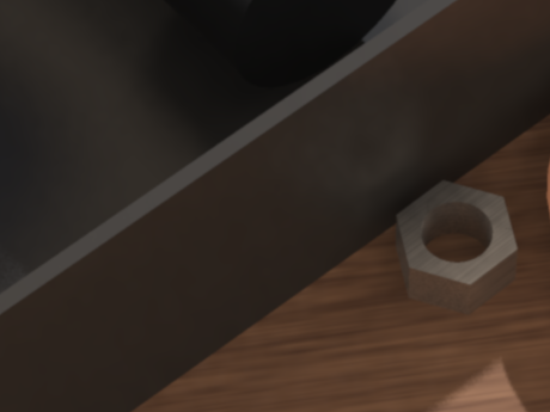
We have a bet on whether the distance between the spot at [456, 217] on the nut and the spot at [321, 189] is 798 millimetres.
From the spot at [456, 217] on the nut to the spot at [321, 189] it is 45 millimetres.
